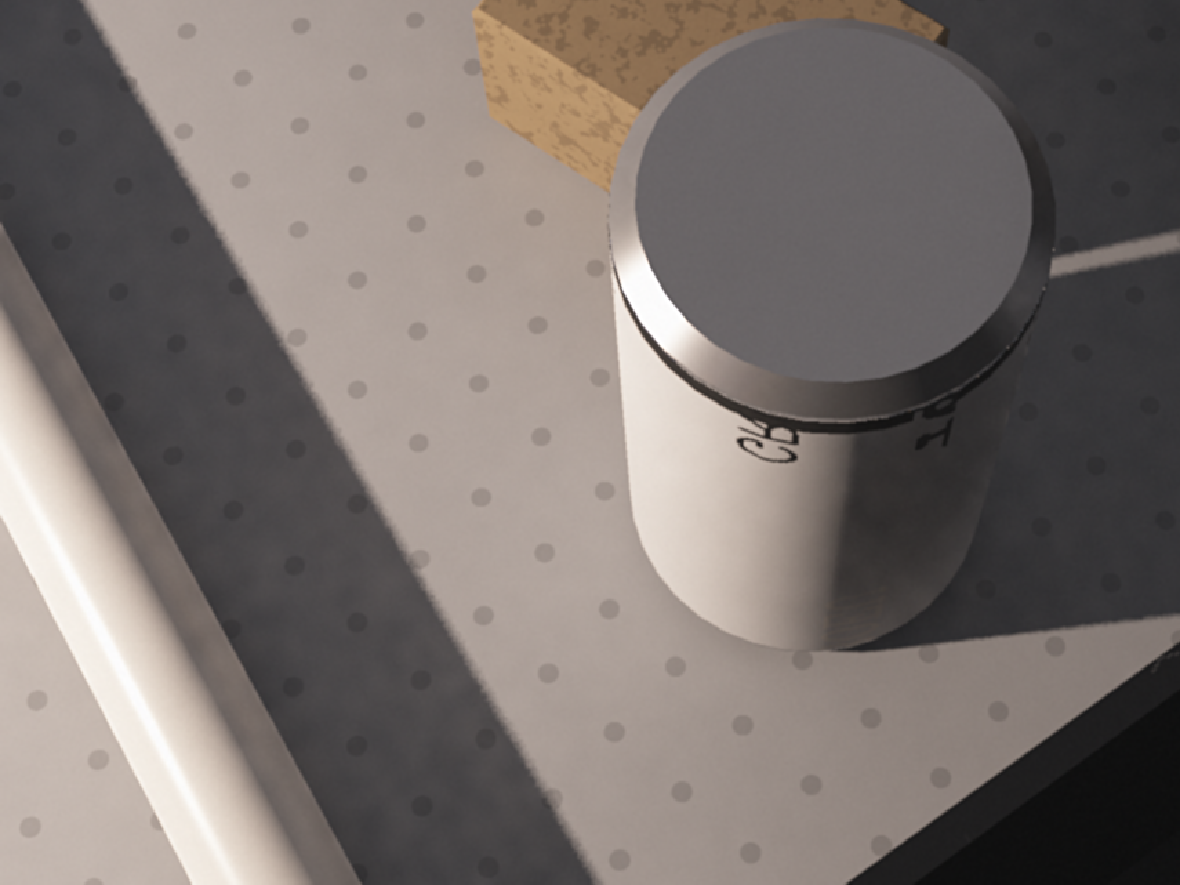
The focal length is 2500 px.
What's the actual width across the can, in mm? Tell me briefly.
66 millimetres wide.
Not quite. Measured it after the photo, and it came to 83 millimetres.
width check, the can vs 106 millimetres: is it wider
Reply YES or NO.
NO.
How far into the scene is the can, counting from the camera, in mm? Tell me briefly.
The camera is 451 millimetres from the can.
